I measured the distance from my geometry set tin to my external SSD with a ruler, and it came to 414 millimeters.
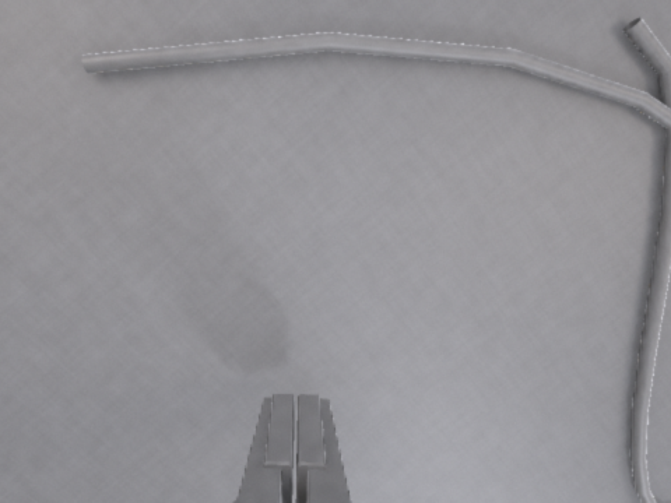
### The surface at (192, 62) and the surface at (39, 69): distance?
roughly 41 millimeters

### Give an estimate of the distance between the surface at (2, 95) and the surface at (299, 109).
roughly 82 millimeters

